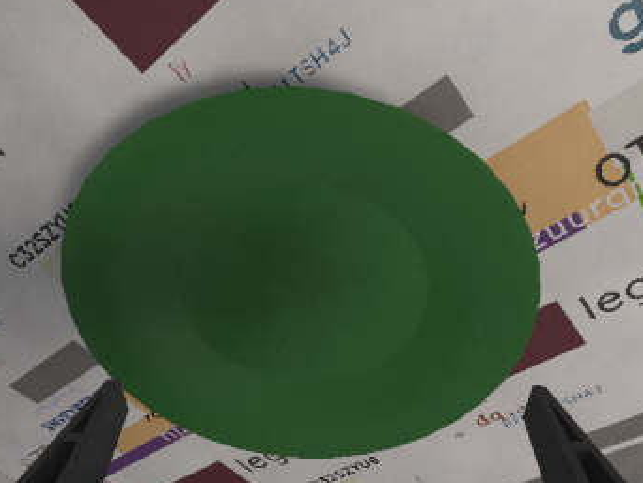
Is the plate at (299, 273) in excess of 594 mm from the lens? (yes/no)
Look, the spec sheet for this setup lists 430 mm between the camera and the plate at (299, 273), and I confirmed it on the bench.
No
